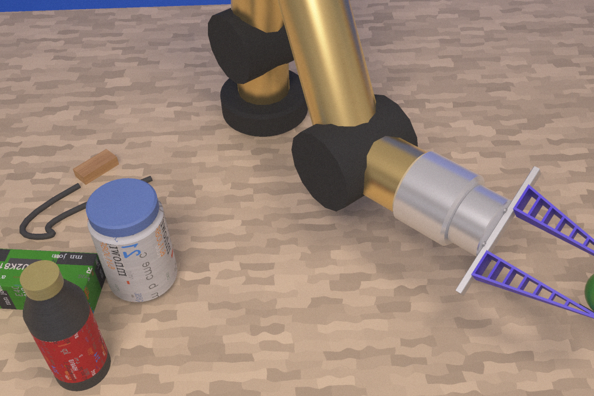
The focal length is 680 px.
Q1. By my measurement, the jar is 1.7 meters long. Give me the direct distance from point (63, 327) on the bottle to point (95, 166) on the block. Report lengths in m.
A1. roughly 0.294 meters

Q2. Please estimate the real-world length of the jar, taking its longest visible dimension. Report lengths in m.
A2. About 0.123 meters, going by the photo. Is 1.7 meters a typo?

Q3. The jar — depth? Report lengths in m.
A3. roughly 0.61 meters

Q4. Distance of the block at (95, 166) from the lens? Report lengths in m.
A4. roughly 0.8 meters

